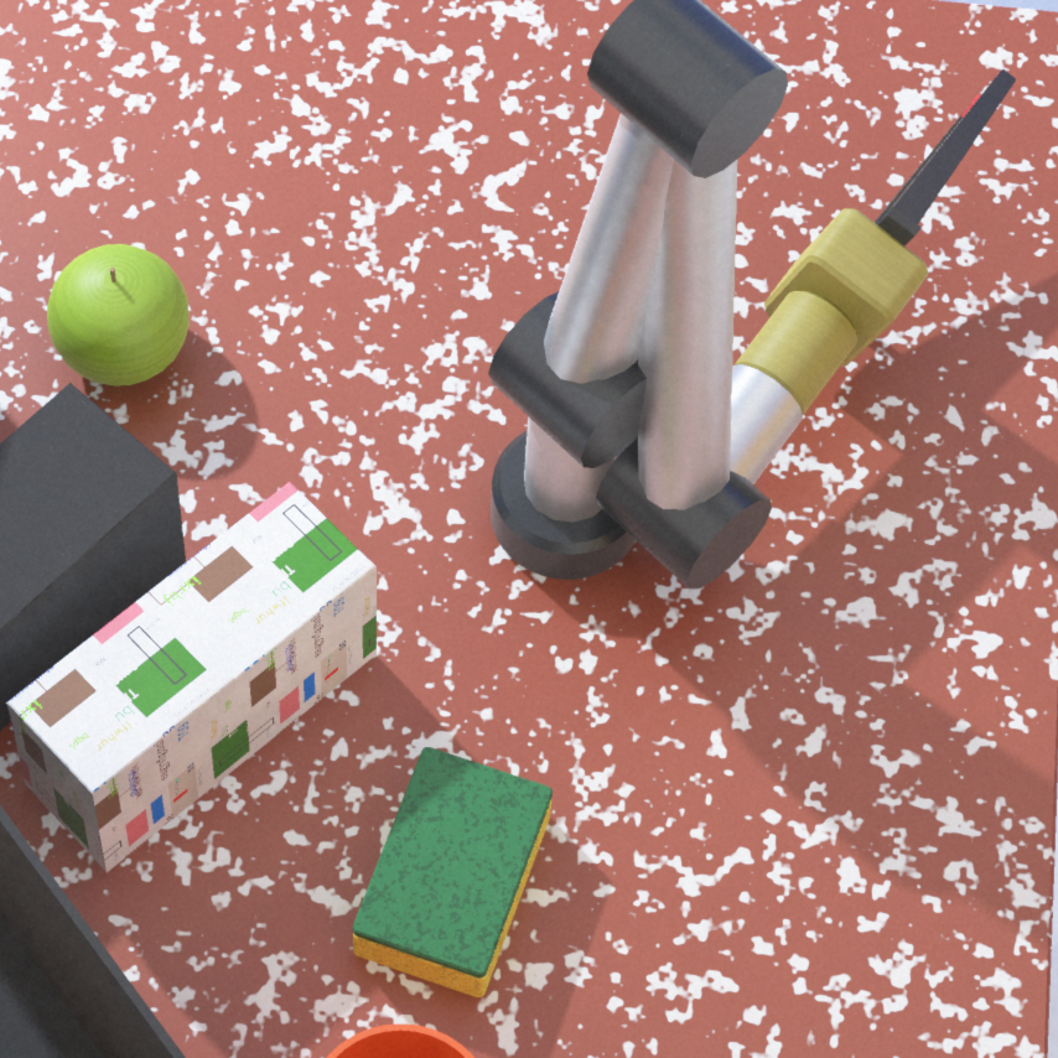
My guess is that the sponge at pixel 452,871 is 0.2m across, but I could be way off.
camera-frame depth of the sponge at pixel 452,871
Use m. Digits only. 1.62
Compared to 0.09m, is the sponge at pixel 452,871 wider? No.
